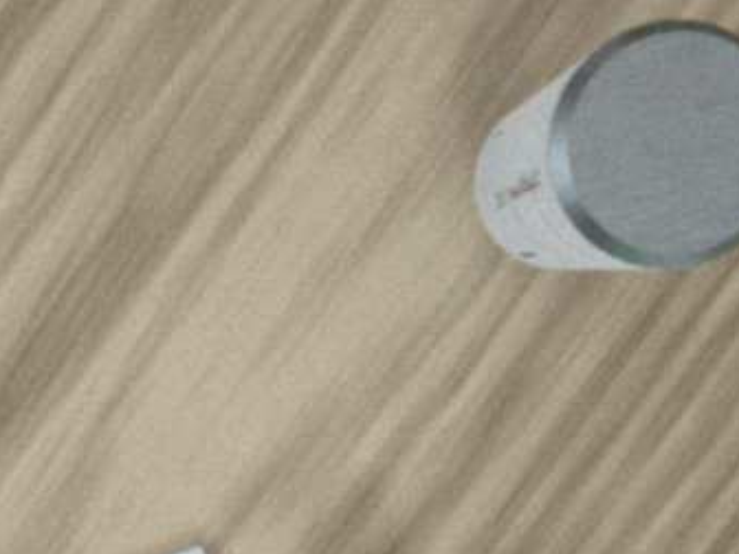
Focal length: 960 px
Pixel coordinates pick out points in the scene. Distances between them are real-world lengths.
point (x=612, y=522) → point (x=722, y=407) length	6.3 centimetres
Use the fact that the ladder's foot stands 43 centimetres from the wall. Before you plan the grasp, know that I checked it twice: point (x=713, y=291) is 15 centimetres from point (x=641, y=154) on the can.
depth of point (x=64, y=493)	38.6 centimetres
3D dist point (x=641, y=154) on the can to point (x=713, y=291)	15 centimetres
